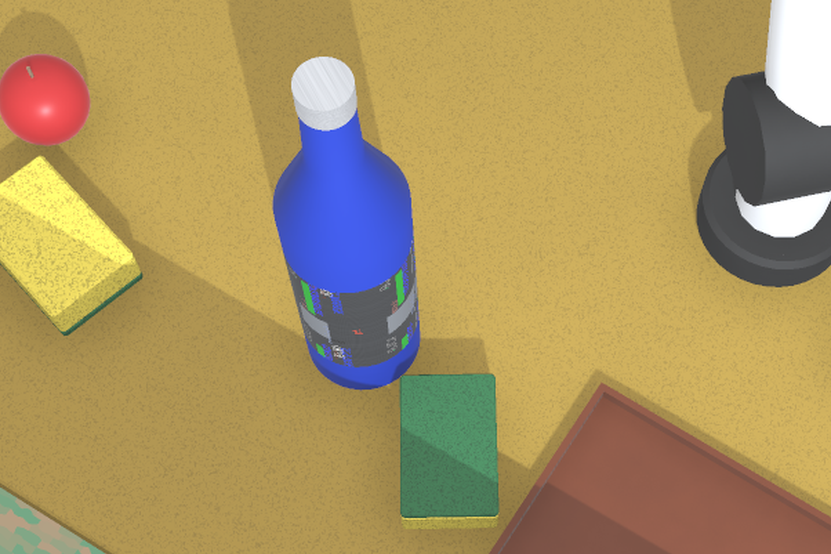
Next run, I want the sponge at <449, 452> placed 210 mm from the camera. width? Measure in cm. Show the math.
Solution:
Distance from the camera ≈ 89.4 cm
Edge pixels: (401, 451), (496, 451)
Size in pixels = 496 − 401 = 95 px
Focal length ≈ 1420 px
True size = distance from the camera × size in pixels ÷ focal length = 89.4 × 95 ÷ 1420 = 6.0 cm
